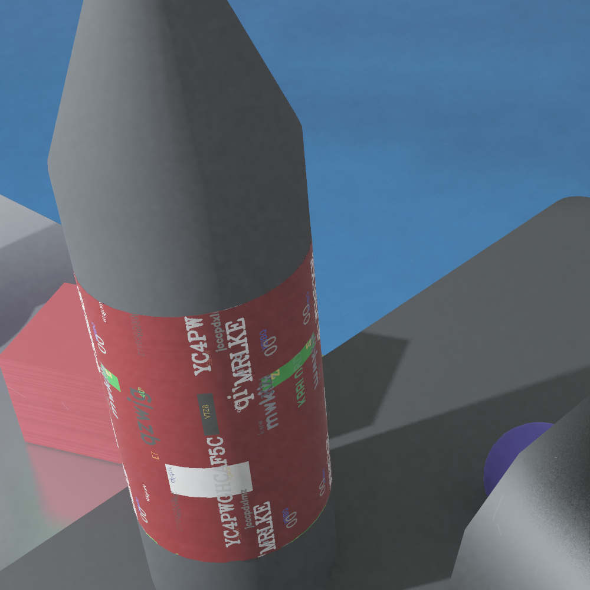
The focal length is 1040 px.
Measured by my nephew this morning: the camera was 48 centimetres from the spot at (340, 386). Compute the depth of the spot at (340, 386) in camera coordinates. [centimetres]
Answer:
48 centimetres
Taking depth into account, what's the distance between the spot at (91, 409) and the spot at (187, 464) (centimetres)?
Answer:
about 12 centimetres
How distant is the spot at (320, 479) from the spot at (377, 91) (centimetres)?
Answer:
about 182.3 centimetres
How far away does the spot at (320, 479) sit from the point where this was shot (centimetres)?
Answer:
about 36.1 centimetres
